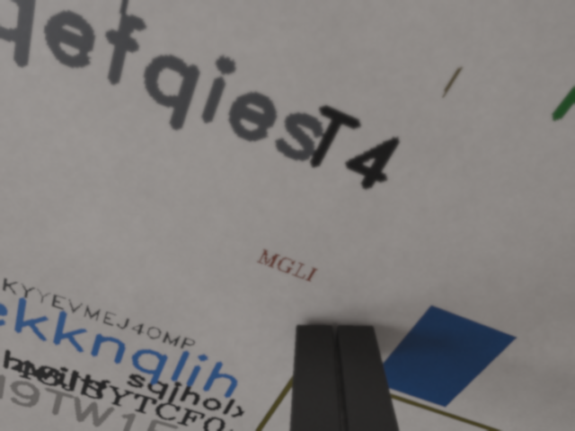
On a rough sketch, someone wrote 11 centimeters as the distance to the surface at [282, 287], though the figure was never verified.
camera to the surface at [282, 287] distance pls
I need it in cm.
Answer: ~9.6 centimeters
